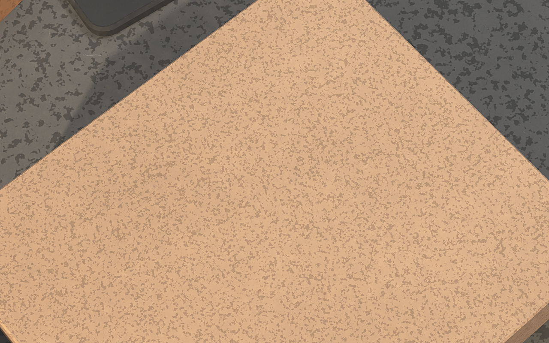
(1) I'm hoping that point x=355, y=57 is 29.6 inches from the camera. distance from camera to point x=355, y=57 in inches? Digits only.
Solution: 20.6
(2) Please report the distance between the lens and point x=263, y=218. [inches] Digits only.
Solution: 19.4
